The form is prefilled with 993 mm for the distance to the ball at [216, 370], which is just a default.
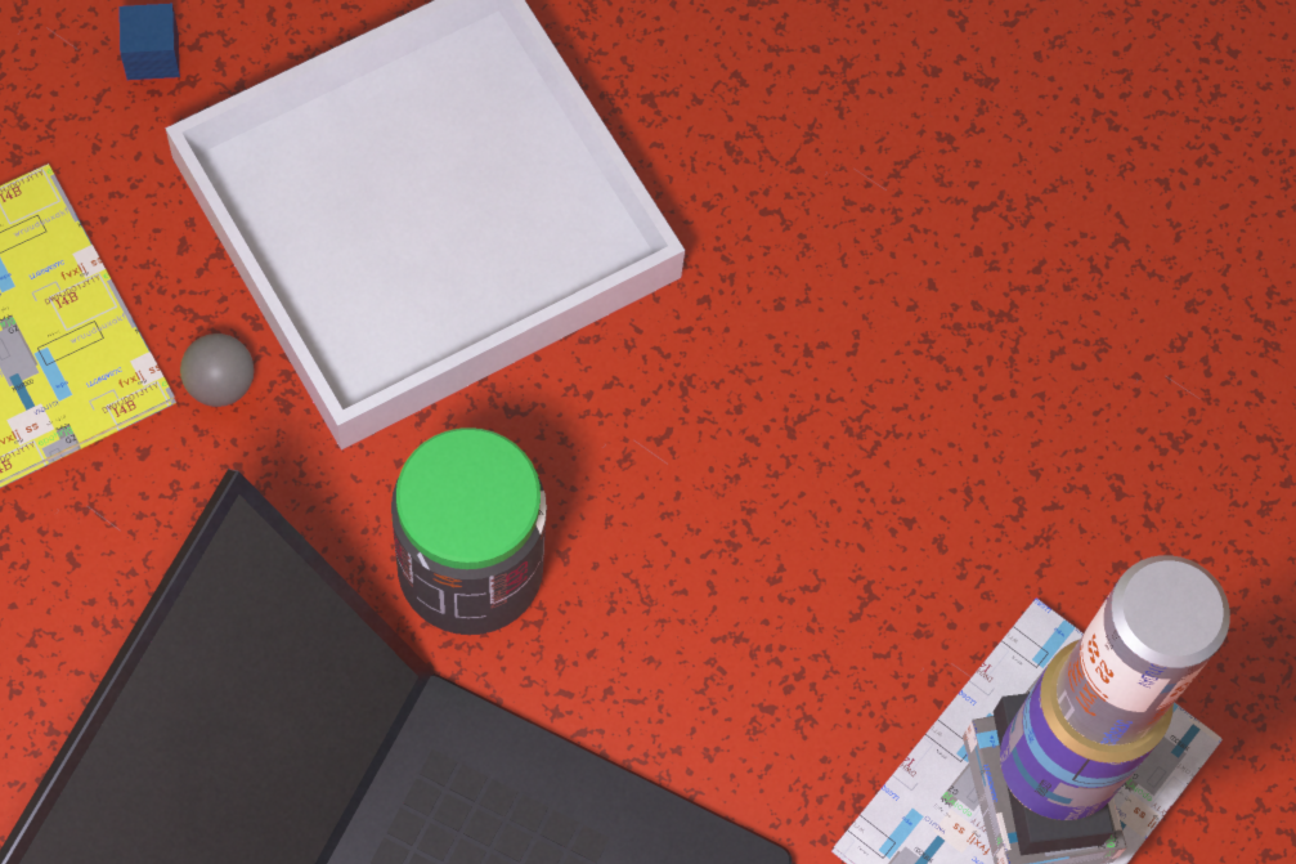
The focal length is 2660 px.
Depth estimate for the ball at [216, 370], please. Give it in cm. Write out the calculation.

True size: about 4.1 cm
Edge pixels: (180, 370), (252, 370)
Size in the image = 252 - 180 = 72 px
Distance = focal length * true size / size in the image = 2660 * 4.1 / 72 = 151.5 cm
